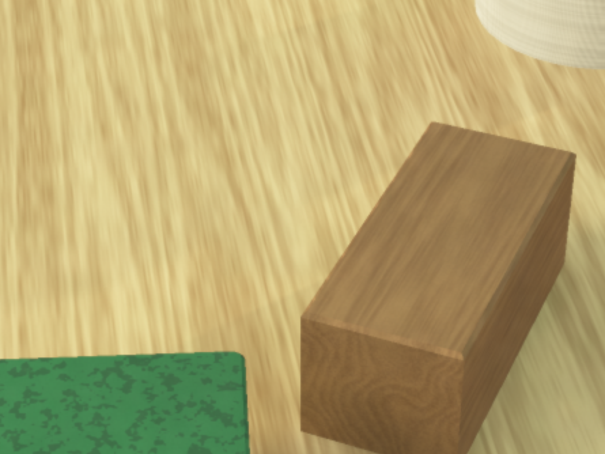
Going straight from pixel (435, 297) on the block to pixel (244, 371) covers 2 inches.
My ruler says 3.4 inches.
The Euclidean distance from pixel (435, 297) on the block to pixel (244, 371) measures 3.4 inches.
